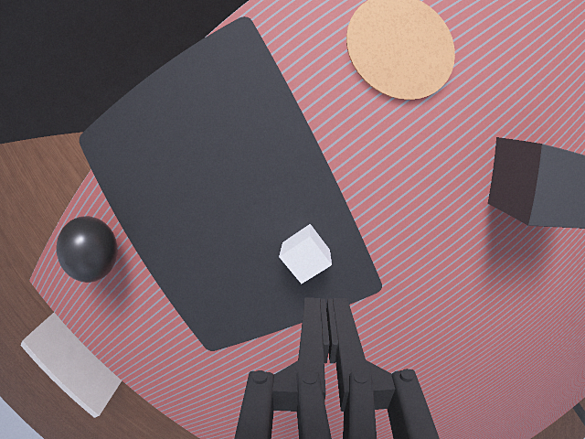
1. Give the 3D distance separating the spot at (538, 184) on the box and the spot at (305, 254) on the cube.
20.4 cm
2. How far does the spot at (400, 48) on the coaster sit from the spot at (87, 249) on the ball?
33.6 cm
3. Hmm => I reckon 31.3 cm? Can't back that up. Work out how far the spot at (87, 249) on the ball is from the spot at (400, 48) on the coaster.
33.6 cm
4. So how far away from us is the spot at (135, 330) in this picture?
33.2 cm
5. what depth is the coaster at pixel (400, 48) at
21.4 cm
